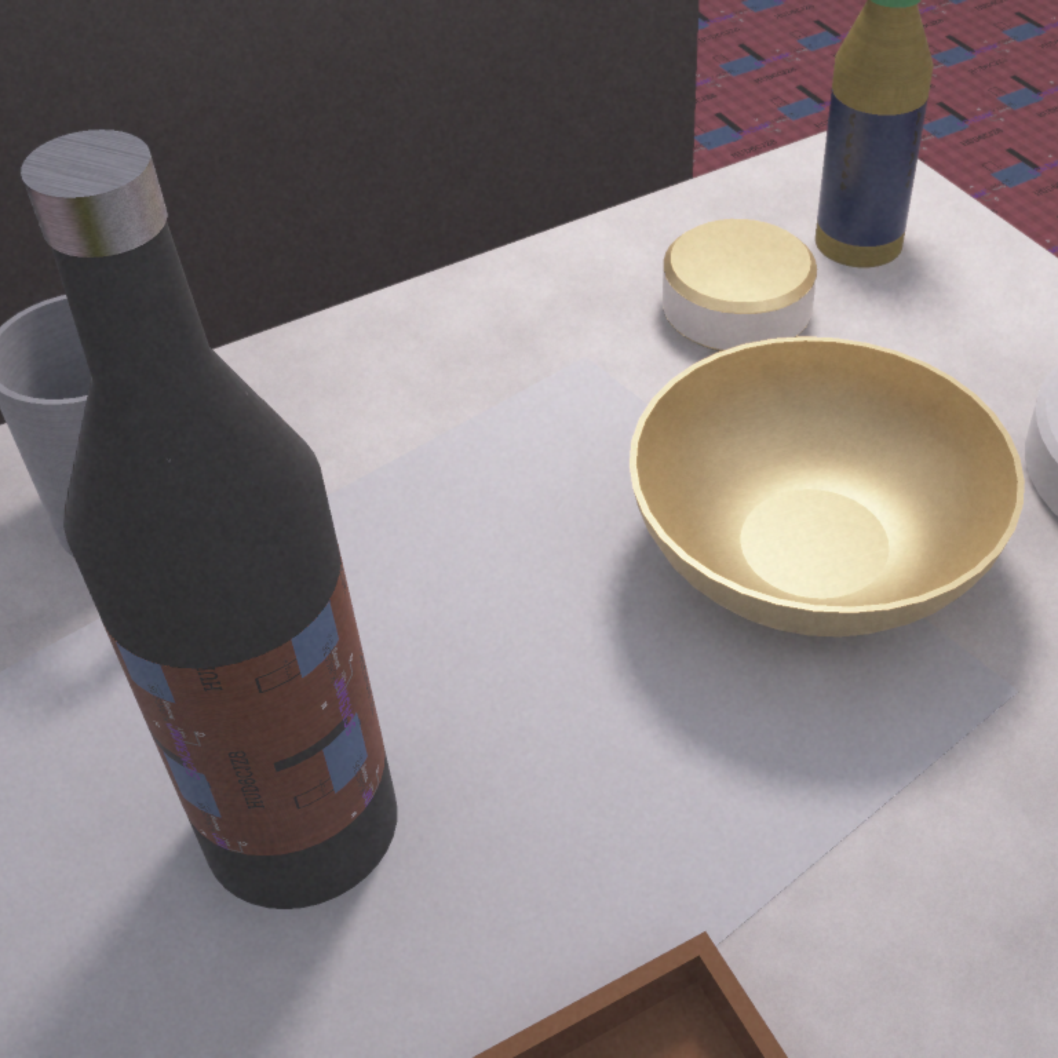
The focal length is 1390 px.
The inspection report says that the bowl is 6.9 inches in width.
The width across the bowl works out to 6.9 inches.
